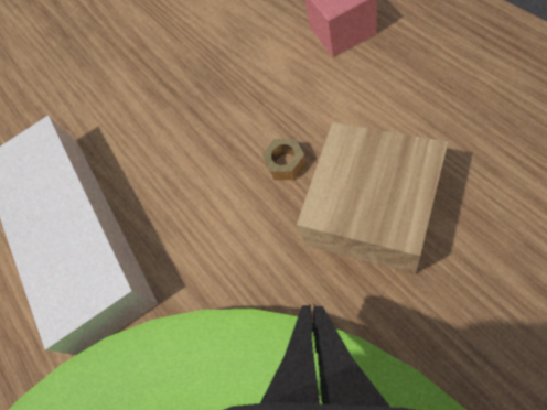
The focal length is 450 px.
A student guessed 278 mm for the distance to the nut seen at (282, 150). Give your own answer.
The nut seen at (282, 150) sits 238 mm from the camera.
